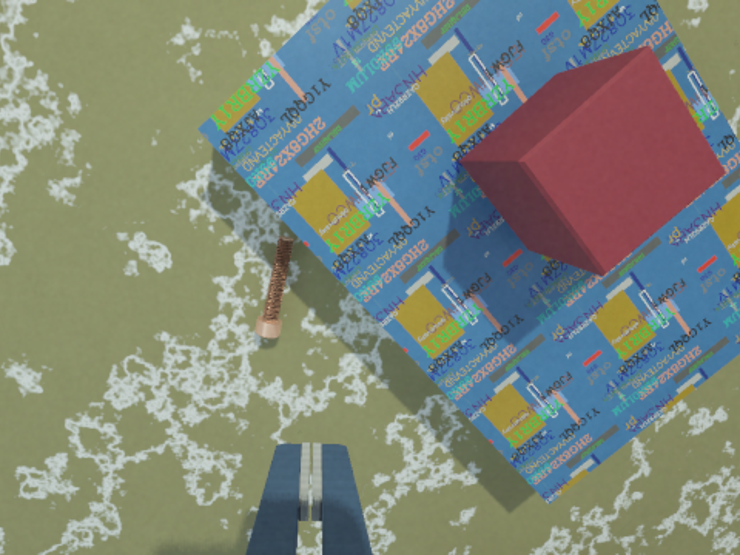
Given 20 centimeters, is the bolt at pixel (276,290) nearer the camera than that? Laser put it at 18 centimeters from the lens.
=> Yes.
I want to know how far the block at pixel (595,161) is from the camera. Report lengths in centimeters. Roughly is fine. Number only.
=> 13
